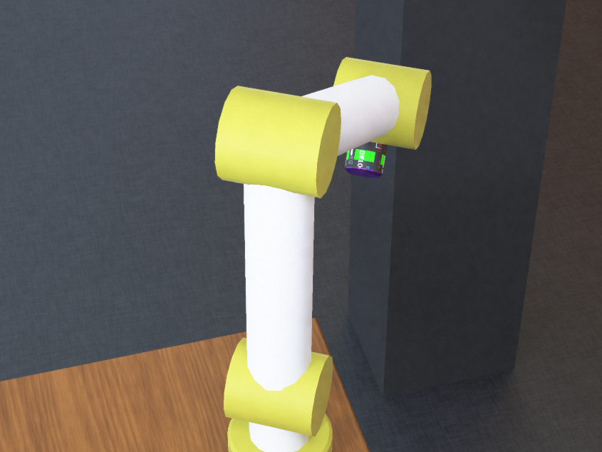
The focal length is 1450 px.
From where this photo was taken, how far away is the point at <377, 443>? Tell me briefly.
The z-distance from the camera to the point at <377, 443> is 3.02 m.
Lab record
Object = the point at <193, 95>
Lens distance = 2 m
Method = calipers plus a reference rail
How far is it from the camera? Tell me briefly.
The point at <193, 95> is at a depth of 2 m.
